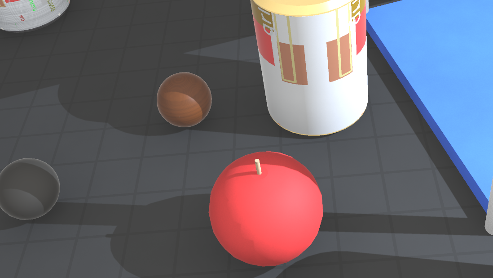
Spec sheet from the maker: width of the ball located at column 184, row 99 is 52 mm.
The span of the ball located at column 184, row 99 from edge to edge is 52 mm.
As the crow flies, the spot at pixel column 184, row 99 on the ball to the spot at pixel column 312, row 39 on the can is 147 mm.
